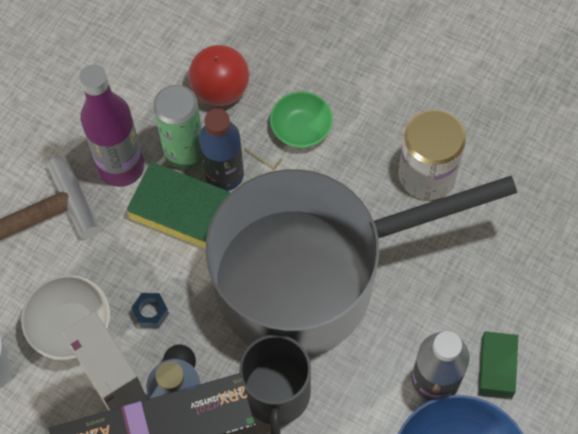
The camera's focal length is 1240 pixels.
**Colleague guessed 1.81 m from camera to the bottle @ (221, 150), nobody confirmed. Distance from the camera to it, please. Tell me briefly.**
About 1.48 m from the camera.

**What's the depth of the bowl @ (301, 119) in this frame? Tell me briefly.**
About 1.62 m from the camera.

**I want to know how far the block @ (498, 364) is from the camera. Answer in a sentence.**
The depth is 1.46 m.

